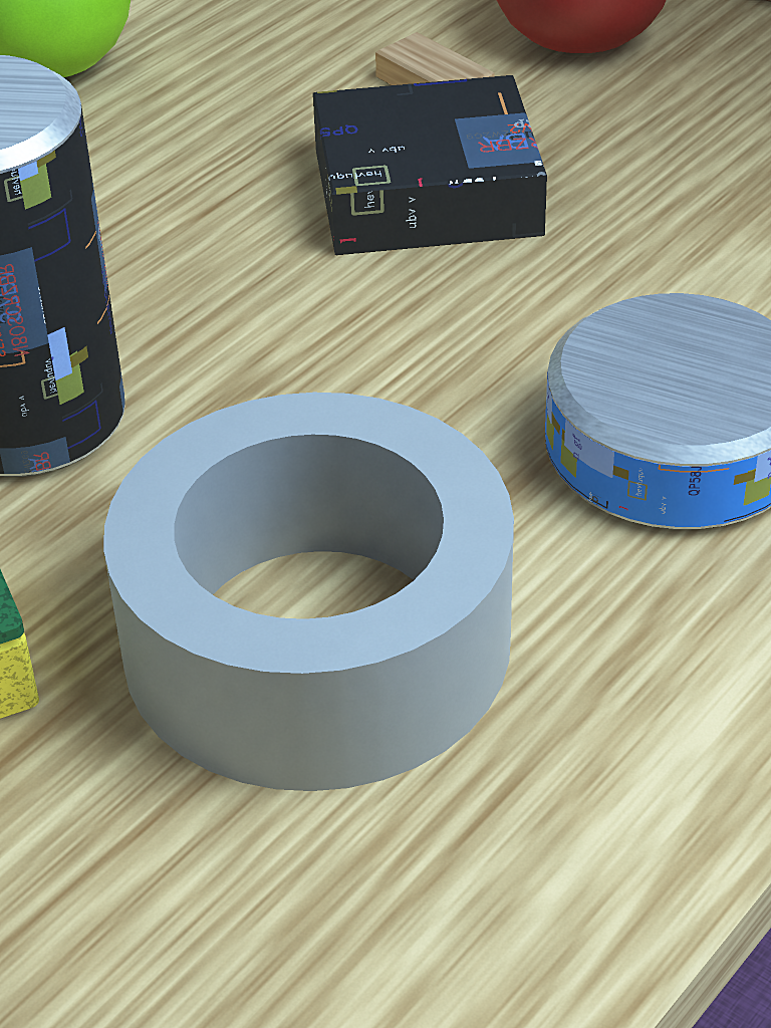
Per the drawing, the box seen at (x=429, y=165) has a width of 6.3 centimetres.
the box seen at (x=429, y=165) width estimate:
6.3 centimetres.
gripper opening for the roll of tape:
8.5 centimetres.
